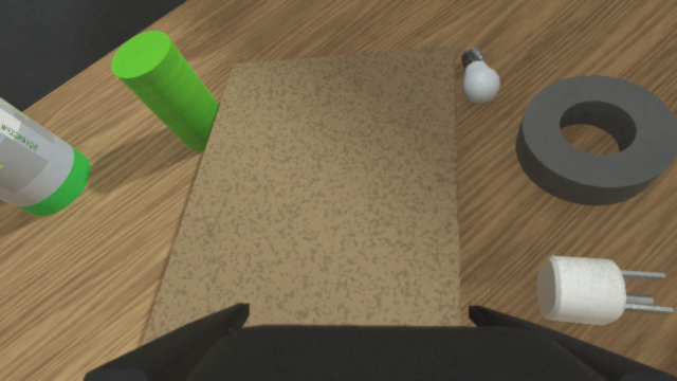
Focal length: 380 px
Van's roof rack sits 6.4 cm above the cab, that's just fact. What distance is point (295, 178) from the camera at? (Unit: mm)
199
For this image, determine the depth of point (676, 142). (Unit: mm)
171
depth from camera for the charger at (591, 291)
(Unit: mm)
140
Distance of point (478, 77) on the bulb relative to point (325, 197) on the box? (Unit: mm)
108
